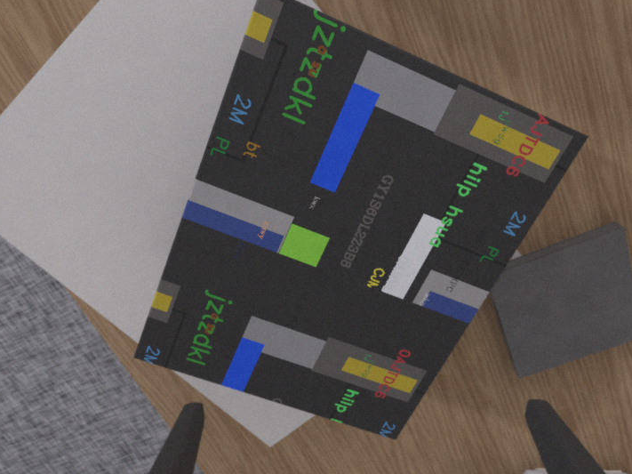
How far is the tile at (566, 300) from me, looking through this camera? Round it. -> Roughly 31 cm.
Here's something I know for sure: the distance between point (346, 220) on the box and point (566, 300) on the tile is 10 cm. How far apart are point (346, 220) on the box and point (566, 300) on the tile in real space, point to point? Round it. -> Straight line: 10 cm.
